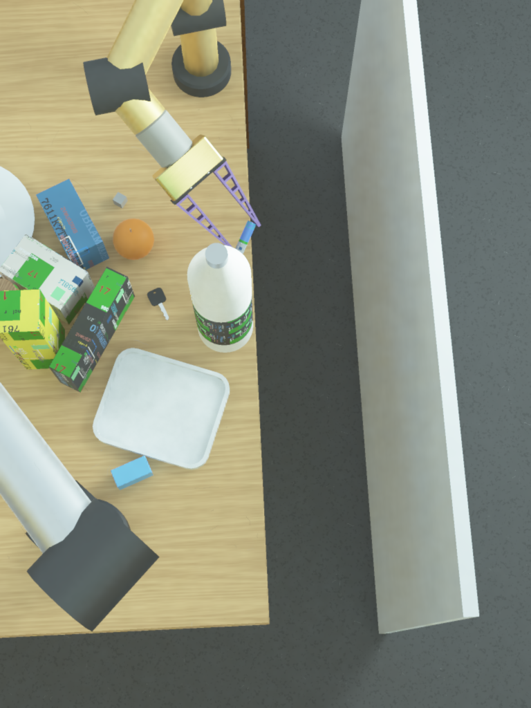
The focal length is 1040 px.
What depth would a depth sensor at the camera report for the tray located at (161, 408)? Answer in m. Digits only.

1.618

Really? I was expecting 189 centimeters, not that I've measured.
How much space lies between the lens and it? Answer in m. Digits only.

1.618

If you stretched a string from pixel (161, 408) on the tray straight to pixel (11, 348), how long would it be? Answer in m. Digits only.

0.249

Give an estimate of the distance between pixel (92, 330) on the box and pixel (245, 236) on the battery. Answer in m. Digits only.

0.271

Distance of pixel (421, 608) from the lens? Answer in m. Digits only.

1.668

